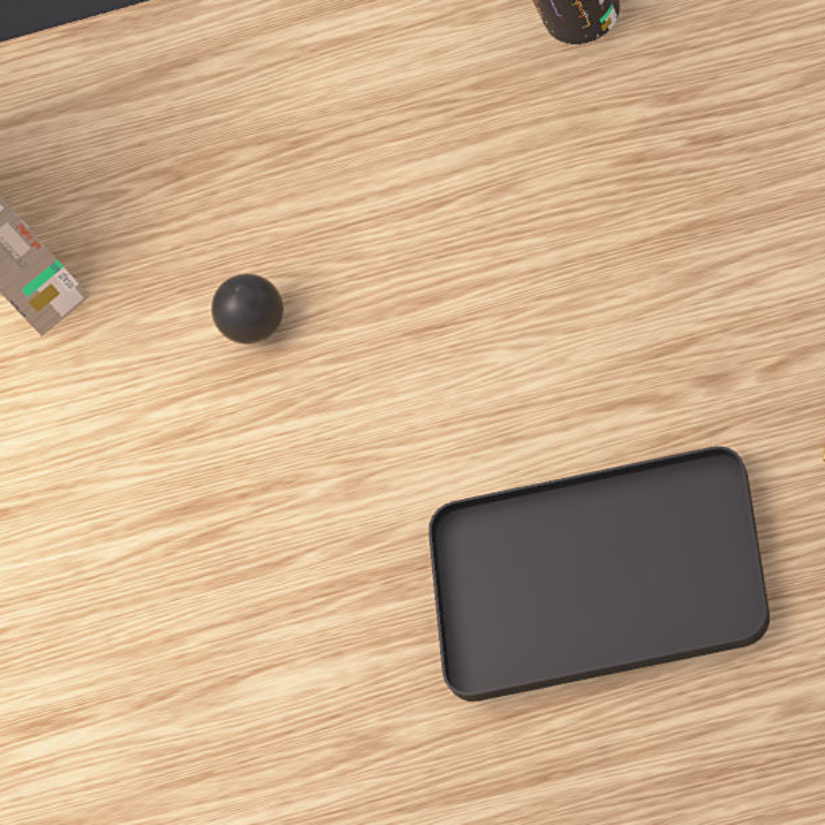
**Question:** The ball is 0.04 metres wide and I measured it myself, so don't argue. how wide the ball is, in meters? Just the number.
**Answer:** 0.04

